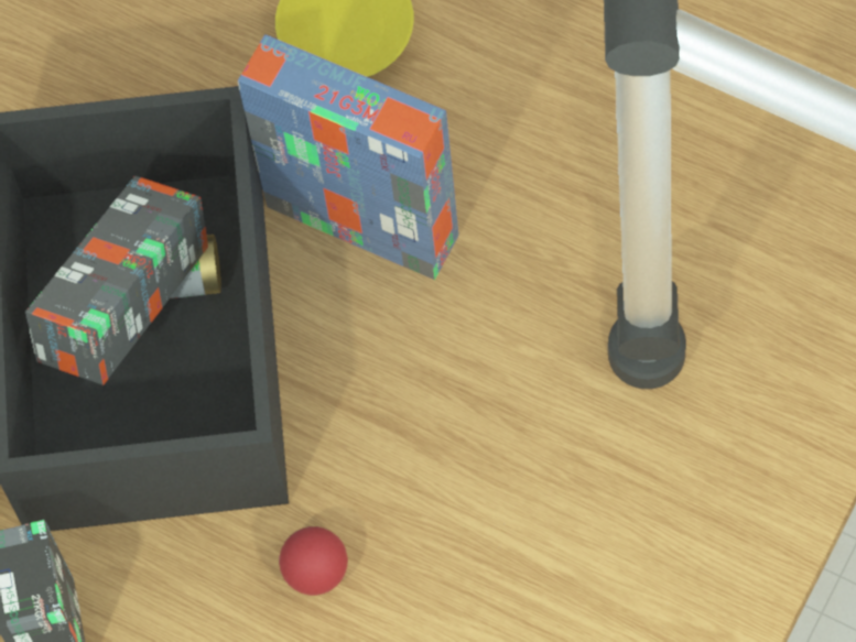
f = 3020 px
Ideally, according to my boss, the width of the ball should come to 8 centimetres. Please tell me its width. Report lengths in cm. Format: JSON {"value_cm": 7}
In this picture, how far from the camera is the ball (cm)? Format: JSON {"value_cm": 288}
